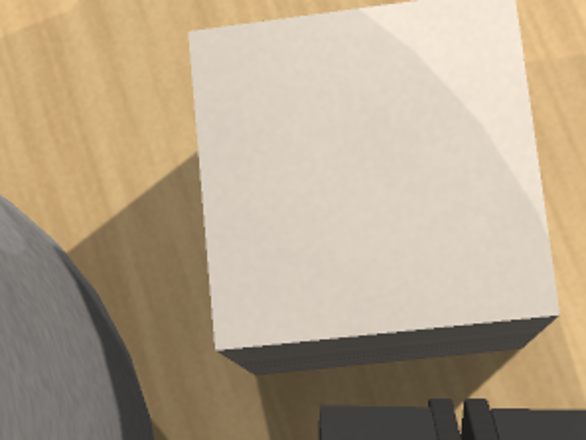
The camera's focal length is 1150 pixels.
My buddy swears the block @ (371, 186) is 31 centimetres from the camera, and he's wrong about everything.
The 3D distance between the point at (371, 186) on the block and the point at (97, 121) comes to 4.7 centimetres.
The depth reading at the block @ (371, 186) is 10.2 centimetres.
